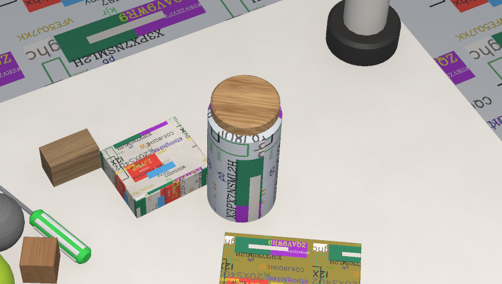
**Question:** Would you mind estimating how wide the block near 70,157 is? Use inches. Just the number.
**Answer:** 2.3

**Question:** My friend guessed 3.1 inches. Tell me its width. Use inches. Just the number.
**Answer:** 2.3

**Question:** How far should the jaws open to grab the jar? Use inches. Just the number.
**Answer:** 2.6

